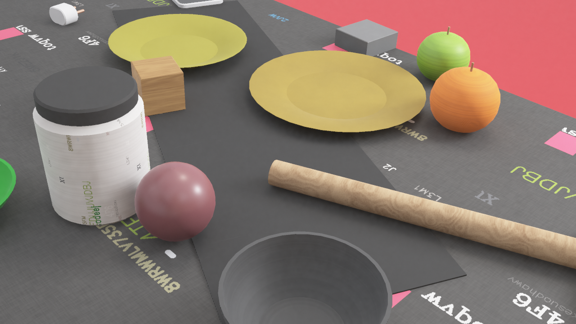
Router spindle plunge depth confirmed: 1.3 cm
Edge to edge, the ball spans 6.5 cm.
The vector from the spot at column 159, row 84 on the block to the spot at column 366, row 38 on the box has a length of 31.4 cm.
